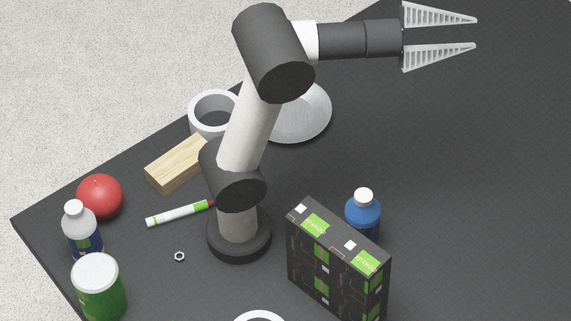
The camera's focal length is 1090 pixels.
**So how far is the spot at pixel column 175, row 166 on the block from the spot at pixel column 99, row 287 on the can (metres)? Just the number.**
0.31

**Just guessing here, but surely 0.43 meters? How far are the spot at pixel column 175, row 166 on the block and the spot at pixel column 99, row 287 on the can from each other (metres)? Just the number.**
0.31

